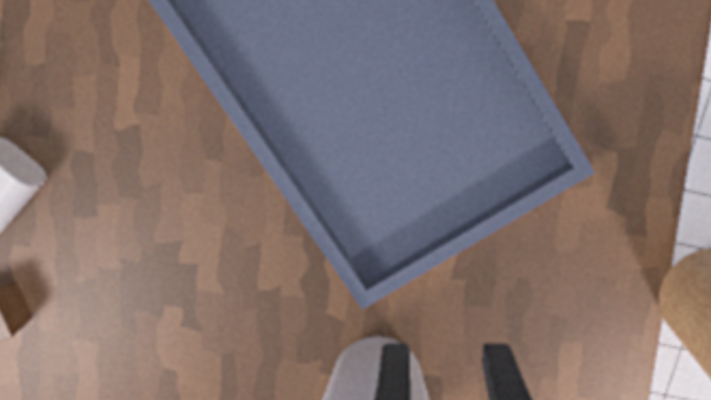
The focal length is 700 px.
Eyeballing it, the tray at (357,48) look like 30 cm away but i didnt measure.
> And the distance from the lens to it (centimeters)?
I'd estimate 36 cm.
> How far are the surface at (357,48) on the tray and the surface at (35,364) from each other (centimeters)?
I'd say 26.3 cm.
